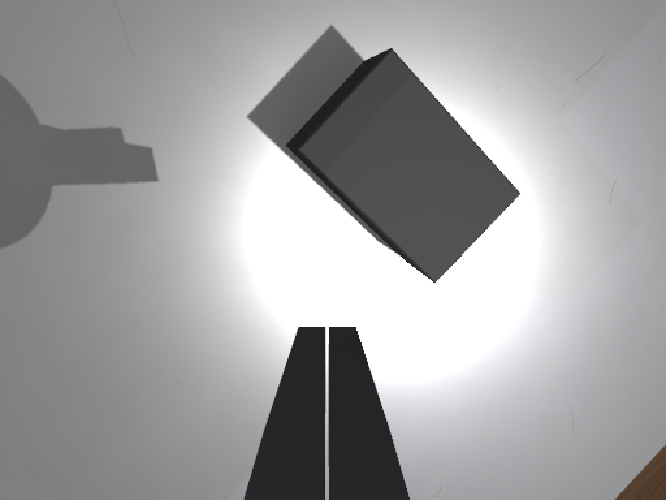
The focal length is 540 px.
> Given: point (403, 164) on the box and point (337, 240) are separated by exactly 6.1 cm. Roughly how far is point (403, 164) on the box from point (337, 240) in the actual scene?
6.1 cm
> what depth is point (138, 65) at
approximately 22.5 cm
